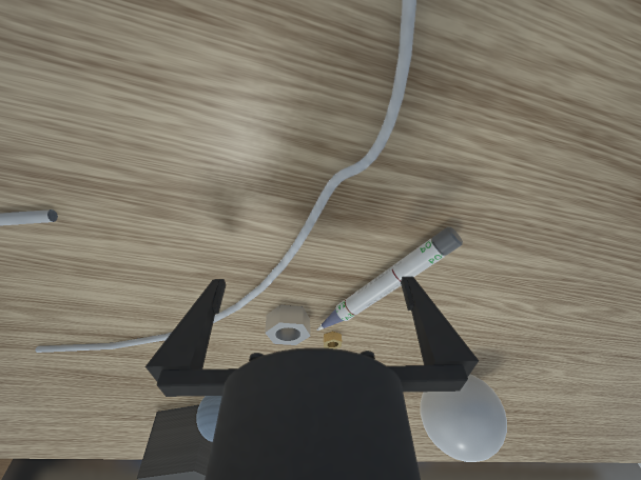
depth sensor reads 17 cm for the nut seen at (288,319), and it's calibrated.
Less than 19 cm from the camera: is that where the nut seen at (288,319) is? Yes.
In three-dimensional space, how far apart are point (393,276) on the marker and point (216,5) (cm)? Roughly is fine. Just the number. 12
